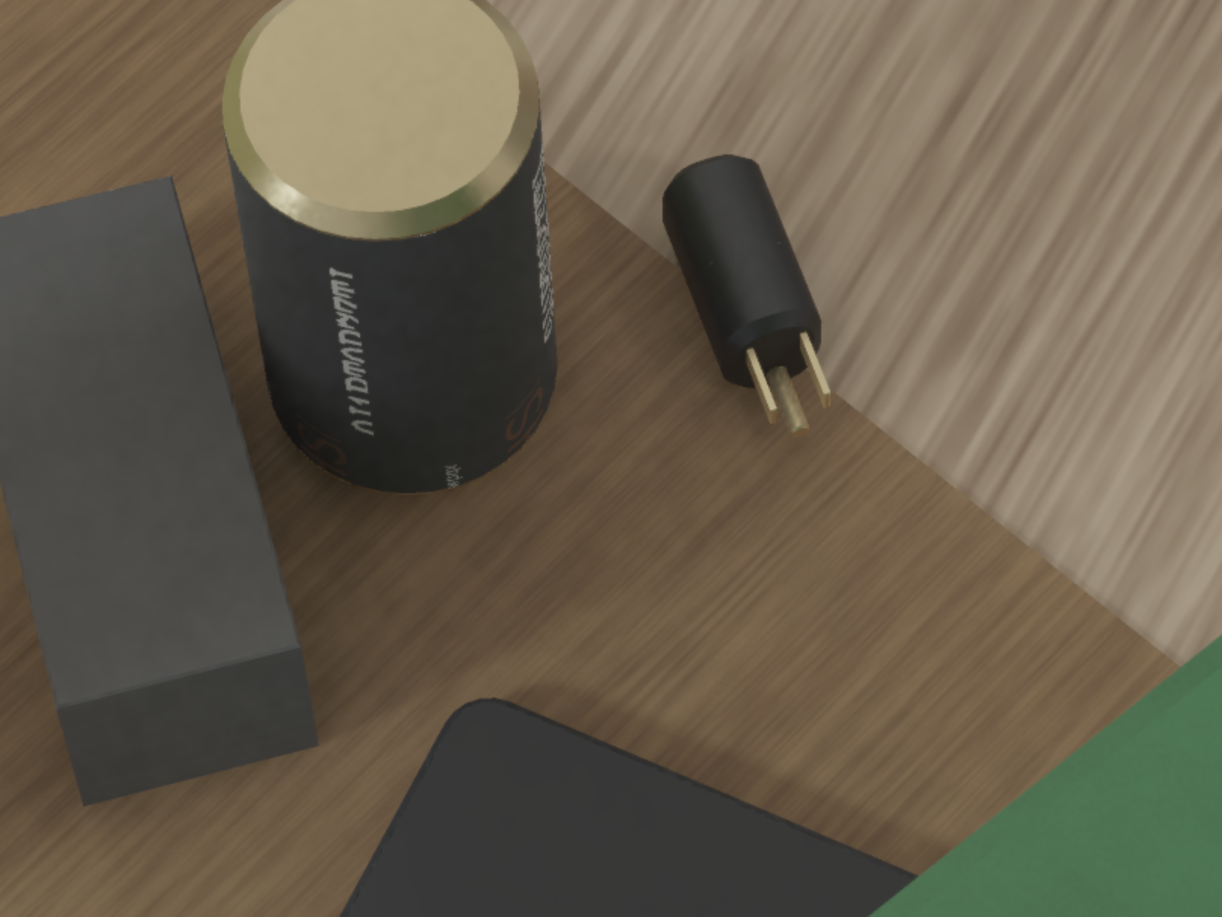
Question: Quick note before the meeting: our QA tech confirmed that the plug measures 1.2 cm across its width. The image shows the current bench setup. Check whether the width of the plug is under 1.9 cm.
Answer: yes

